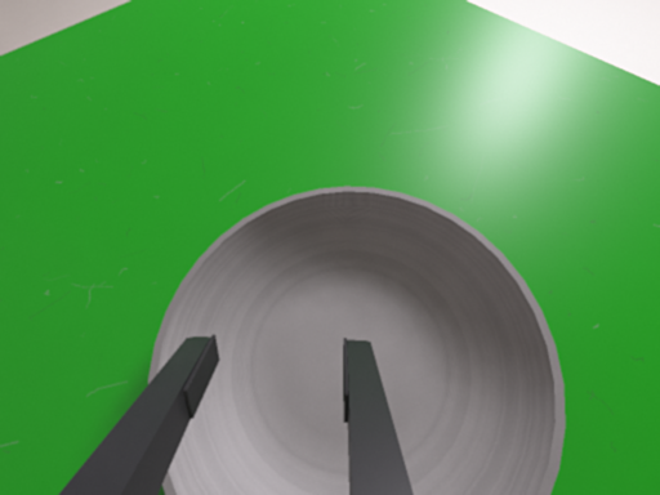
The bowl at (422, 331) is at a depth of 14.7 centimetres.
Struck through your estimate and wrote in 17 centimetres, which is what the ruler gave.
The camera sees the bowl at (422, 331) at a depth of 17 centimetres.
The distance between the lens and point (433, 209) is 17.2 centimetres.
